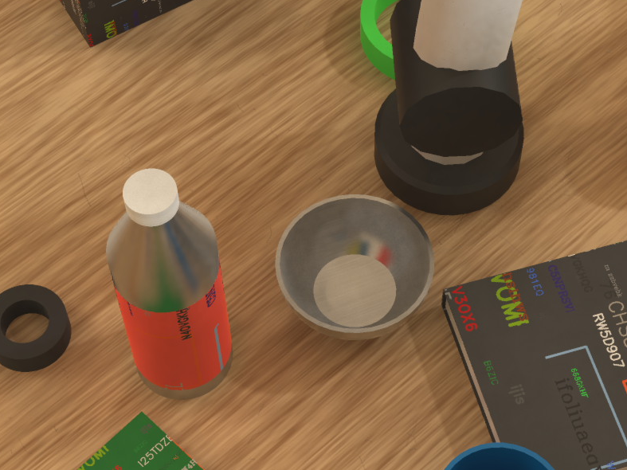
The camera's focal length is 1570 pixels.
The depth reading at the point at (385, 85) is 115.6 cm.
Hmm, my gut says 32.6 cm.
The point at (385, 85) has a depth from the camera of 115.6 cm.
